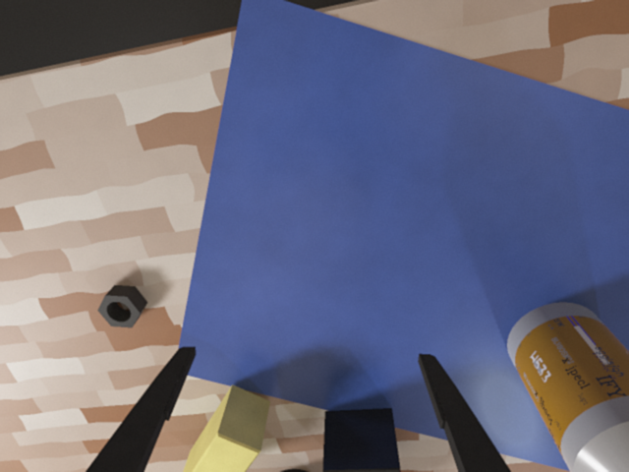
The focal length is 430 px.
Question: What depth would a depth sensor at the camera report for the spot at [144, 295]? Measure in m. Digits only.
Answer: 0.302

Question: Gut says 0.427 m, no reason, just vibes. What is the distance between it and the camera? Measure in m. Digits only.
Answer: 0.302

